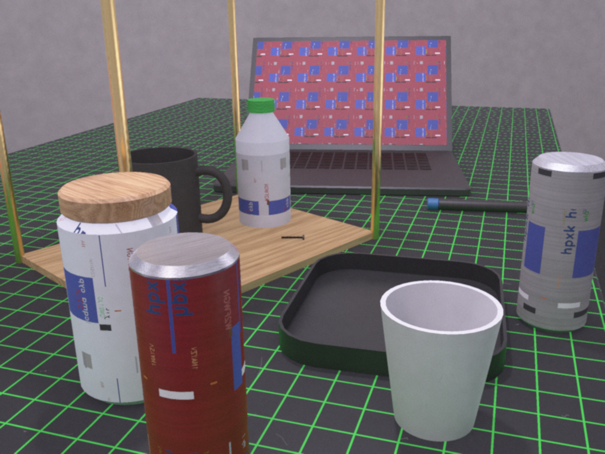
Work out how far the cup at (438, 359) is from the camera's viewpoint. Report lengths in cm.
34.8
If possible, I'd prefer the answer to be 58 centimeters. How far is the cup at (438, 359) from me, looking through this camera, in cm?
34.8
